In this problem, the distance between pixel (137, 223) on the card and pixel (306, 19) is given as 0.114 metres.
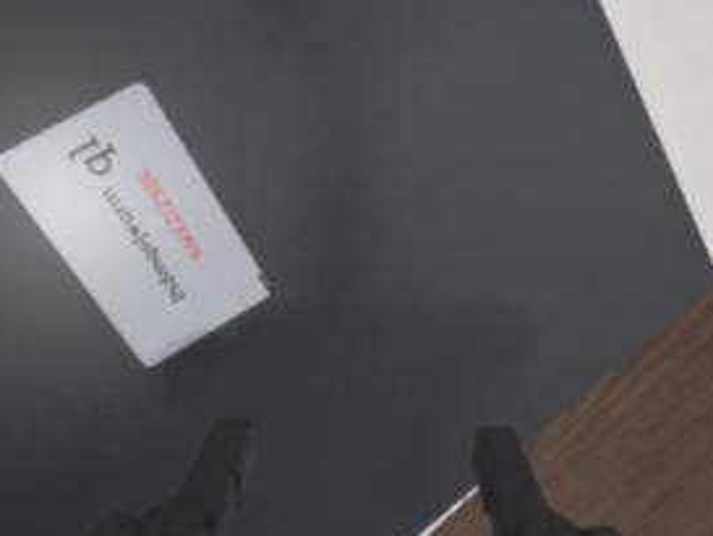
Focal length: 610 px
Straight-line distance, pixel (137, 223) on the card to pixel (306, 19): 0.114 metres.
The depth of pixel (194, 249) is 0.276 metres.
